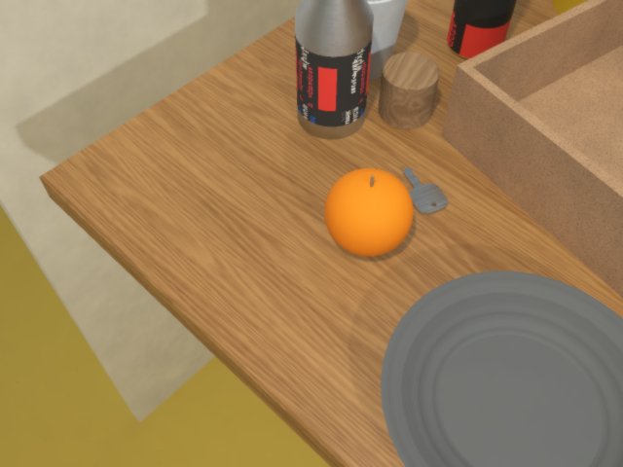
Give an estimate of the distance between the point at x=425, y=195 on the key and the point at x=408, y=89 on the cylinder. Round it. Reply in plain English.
Just about 3 inches.
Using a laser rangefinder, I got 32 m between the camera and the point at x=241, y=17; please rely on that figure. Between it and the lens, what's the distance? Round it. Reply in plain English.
32 m can't be right. It looks like about 32 inches.
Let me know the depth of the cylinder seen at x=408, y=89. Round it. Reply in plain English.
Roughly 20 inches from the viewpoint.
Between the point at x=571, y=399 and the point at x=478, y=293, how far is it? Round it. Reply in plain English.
That's roughly 3 inches.
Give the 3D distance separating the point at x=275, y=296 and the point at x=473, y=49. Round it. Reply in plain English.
Roughly 12 inches.
